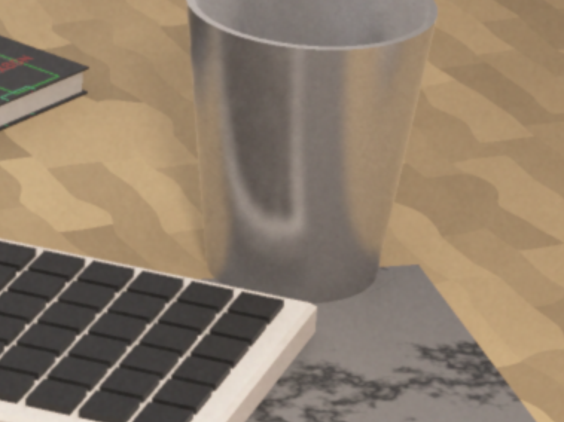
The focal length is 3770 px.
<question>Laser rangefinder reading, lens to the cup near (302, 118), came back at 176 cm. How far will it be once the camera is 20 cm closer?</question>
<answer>156 cm</answer>
